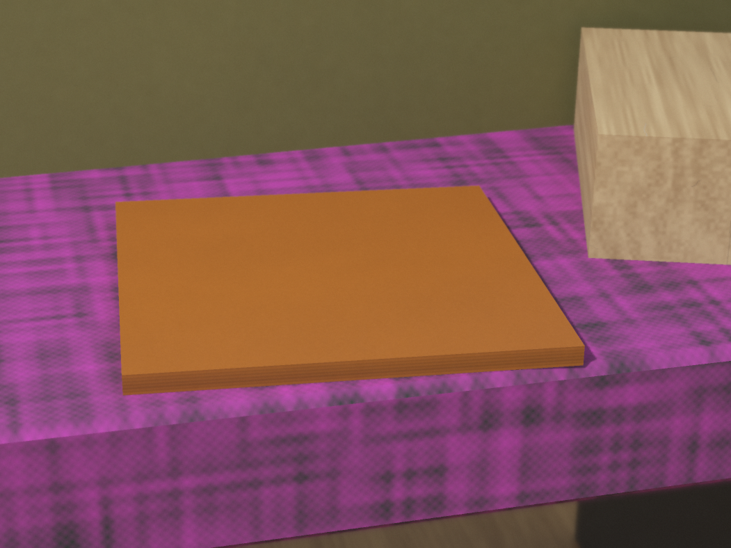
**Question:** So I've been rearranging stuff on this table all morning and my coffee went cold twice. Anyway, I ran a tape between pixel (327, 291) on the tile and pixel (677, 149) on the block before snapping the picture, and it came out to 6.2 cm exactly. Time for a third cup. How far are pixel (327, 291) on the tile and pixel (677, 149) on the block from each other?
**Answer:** 6.2 cm

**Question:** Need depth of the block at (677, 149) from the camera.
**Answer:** 24.4 cm

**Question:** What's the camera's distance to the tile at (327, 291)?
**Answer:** 23.2 cm

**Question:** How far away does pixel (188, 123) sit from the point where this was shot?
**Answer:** 29.1 cm

